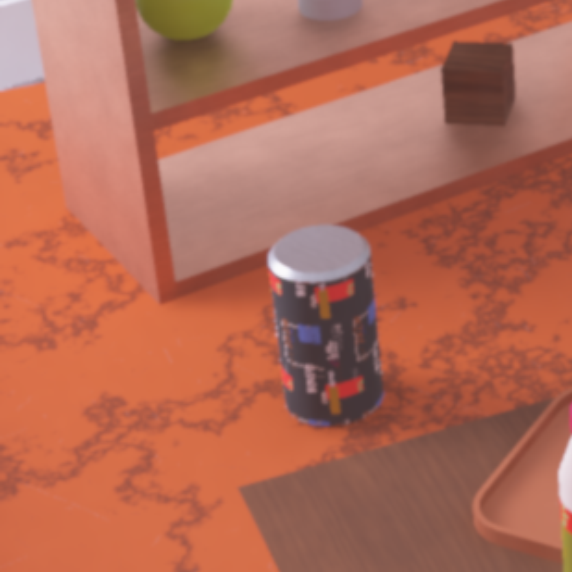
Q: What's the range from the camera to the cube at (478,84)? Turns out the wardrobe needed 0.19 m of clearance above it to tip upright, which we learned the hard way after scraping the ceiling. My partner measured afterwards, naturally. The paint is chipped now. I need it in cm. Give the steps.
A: Actual size ≈ 5.6 cm
Endpoints: (443, 83), (513, 83)
Apparent size = 513 − 443 = 70 px
Focal length ≈ 2390 px
Depth = focal length × actual size ÷ apparent size = 2390 × 5.6 ÷ 70 = 191.2 cm
